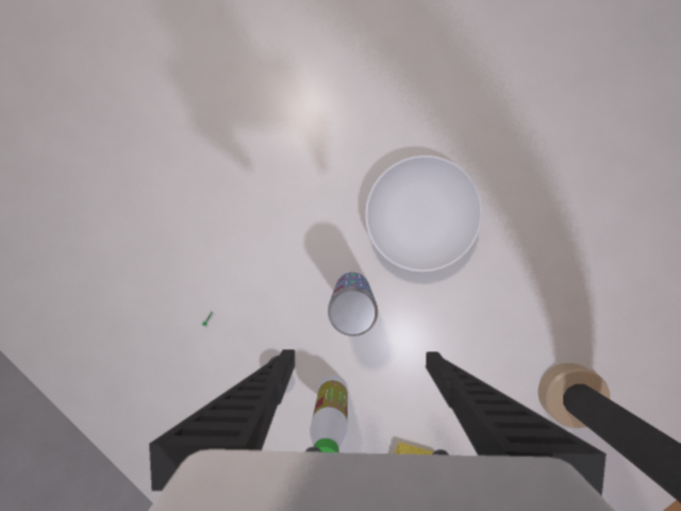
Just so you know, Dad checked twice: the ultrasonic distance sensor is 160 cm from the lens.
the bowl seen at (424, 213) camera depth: 39 cm
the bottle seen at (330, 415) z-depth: 31.9 cm
